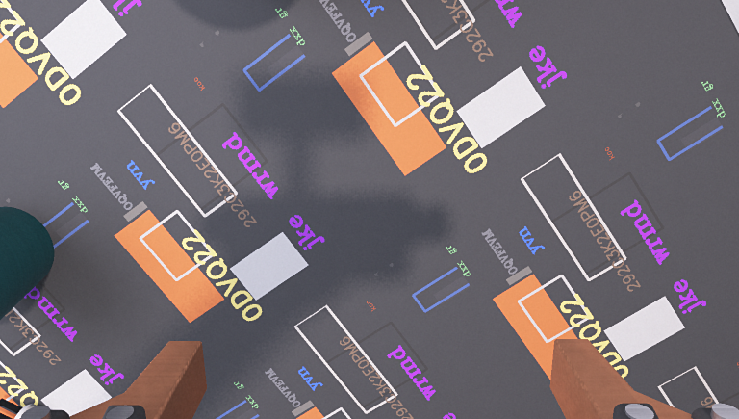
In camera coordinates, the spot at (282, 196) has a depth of 0.36 m.
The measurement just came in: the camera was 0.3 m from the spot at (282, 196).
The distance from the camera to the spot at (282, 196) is 0.3 m.
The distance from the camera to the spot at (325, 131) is 0.29 m.
